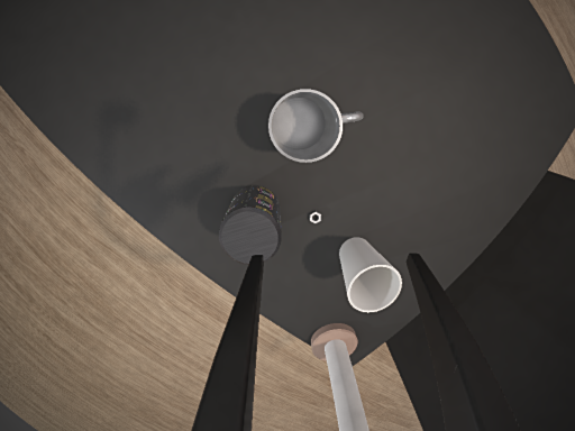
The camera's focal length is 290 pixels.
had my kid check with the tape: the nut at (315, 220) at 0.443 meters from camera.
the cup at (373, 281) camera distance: 0.426 meters
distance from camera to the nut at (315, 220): 0.443 meters
